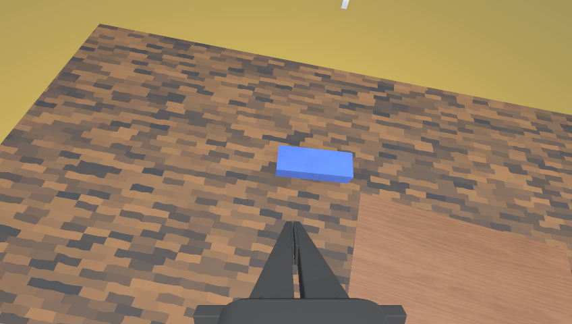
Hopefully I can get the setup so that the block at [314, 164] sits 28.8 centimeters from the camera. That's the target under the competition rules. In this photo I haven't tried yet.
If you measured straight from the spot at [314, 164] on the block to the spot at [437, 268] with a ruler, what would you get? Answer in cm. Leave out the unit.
19.7
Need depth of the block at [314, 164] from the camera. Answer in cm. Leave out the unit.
29.8
